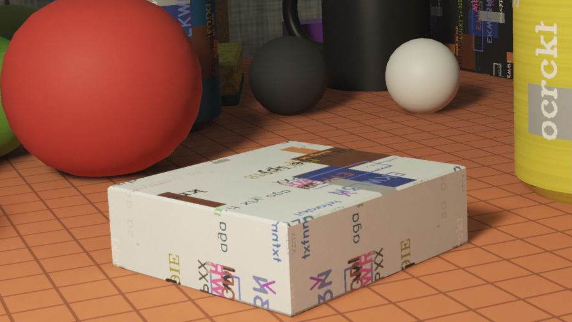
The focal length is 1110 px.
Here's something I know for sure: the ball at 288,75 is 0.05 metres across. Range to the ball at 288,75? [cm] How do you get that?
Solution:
Real size = 5.0 cm (from the question)
Edges: (248, 75), (328, 75)
Apparent size = 328 - 248 = 80 px
Distance = focal length · real size / apparent size = 1110 · 5.0 / 80 = 69.4 cm
